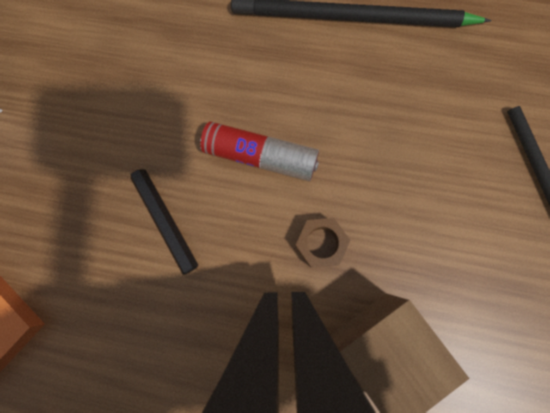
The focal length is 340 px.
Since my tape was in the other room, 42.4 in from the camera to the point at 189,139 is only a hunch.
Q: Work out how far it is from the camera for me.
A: 6.3 in.
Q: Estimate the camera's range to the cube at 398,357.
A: 4.3 in.
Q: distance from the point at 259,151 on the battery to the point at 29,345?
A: 5.1 in.
